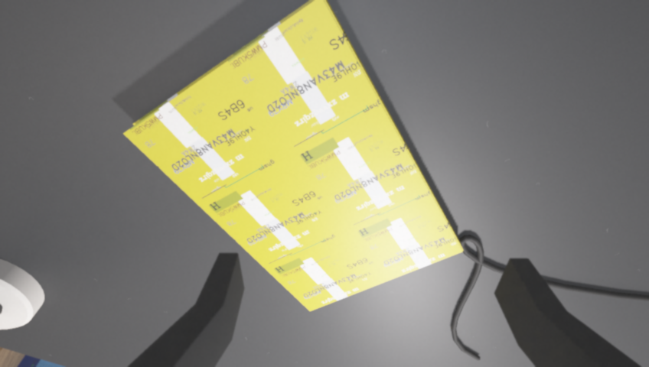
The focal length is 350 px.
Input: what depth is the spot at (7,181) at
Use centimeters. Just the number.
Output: 27.5
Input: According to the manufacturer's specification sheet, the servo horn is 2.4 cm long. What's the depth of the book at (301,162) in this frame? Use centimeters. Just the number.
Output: 24.9
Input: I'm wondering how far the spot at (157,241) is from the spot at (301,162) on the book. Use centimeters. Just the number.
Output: 16
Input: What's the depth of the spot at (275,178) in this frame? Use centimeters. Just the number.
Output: 25.6
